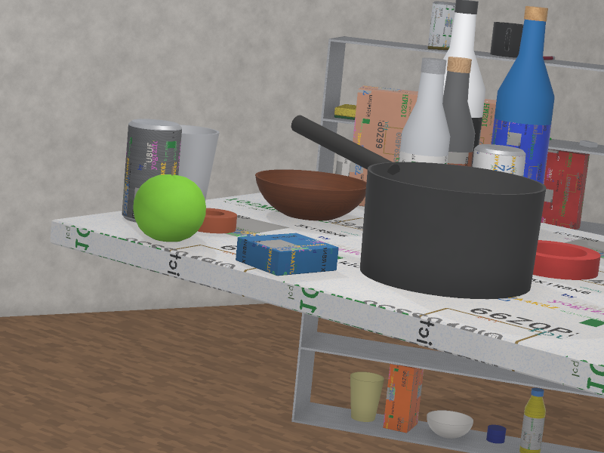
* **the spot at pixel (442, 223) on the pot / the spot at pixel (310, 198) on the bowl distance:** 1.2 ft.
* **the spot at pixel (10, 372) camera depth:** 12.5 ft.
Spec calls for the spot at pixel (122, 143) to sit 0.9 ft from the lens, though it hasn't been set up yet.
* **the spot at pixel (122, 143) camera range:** 14.5 ft.
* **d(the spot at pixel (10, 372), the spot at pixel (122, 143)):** 2.9 ft.
